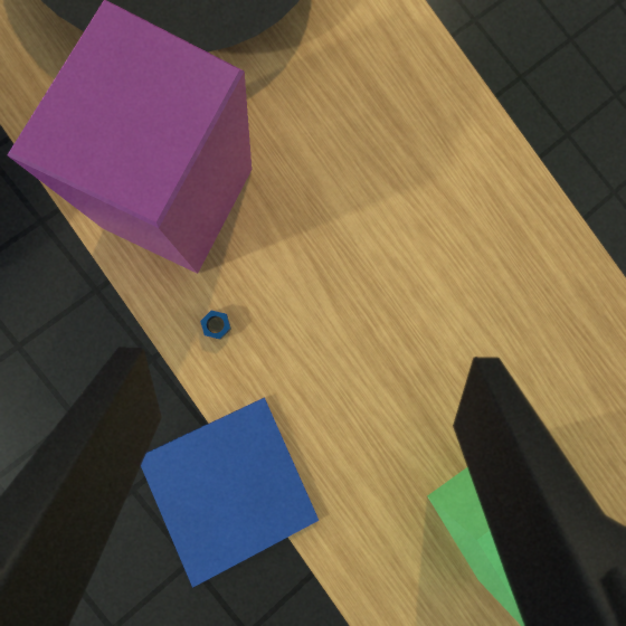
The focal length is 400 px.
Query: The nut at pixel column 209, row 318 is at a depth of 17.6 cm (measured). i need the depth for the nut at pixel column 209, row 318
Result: That's 17.6 cm.
